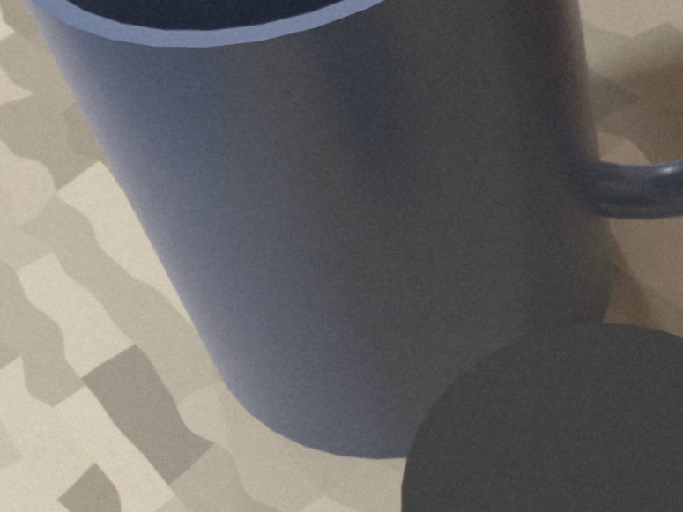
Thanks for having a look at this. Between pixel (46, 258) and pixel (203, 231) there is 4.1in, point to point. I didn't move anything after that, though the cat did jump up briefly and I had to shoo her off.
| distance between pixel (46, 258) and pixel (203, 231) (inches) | 4.1 |
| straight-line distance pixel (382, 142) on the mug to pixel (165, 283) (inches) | 4.5 |
